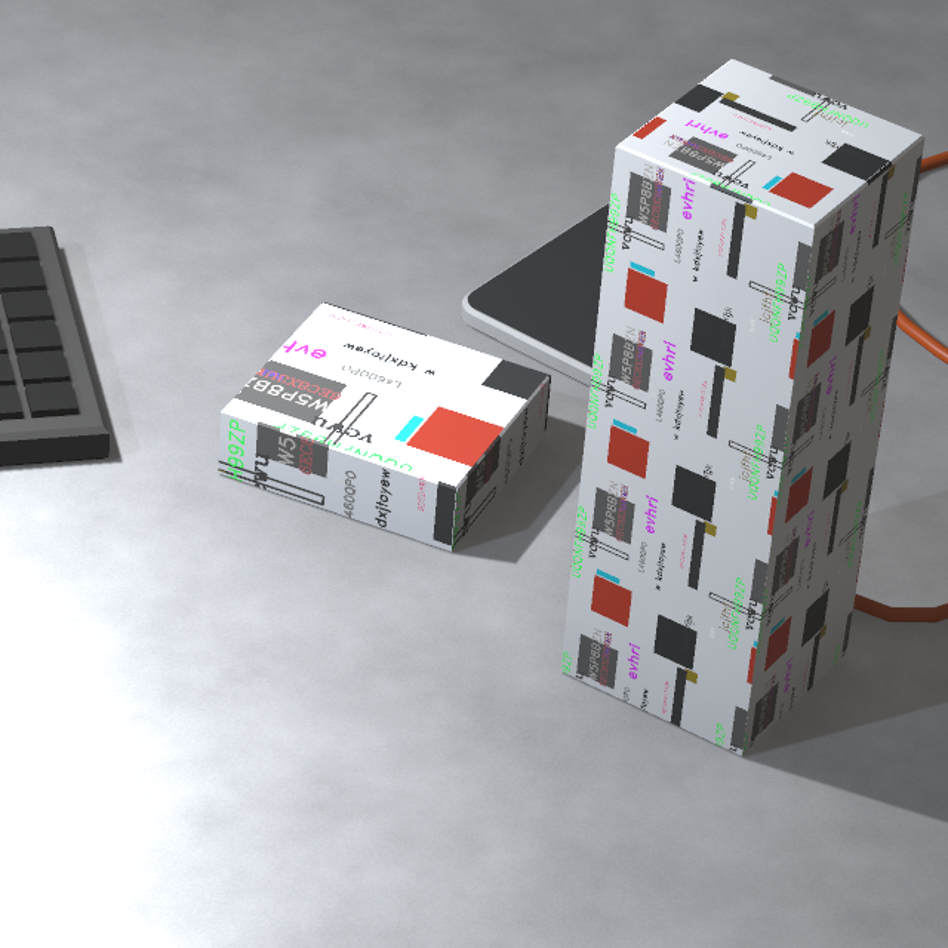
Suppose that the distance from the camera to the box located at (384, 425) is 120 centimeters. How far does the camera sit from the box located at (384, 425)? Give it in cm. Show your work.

Depth ≈ 120.0 cm (given)
No estimate is needed, so the answer is 120.0 cm.
